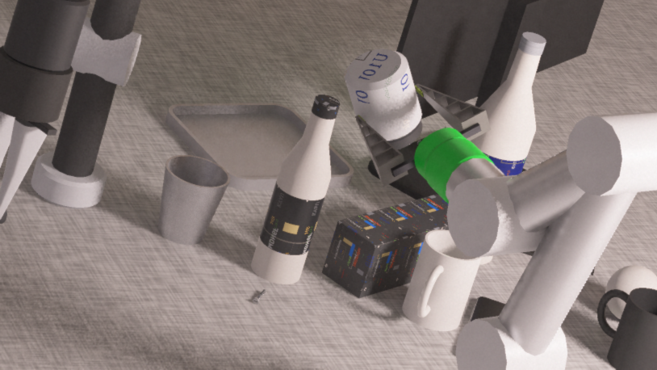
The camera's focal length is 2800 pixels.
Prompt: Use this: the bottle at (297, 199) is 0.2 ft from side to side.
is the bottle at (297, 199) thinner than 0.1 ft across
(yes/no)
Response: No

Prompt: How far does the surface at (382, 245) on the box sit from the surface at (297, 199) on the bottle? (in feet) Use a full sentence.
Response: The surface at (297, 199) on the bottle and the surface at (382, 245) on the box are 0.4 ft apart.

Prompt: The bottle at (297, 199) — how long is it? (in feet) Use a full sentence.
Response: Along its longest axis, the bottle at (297, 199) measures 0.8 ft.

